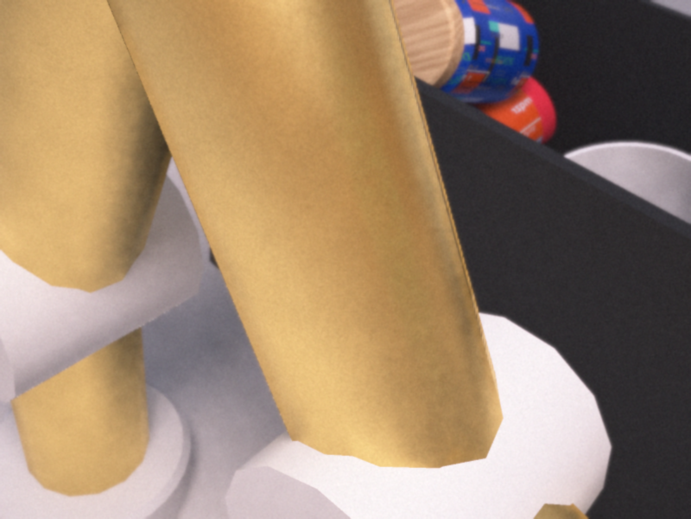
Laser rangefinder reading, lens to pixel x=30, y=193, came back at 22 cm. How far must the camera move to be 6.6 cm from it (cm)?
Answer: 15.4 cm
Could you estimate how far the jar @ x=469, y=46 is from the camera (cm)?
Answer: ~42.5 cm
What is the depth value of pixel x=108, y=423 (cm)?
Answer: ~33.2 cm
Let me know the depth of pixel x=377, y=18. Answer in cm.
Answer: ~15.1 cm
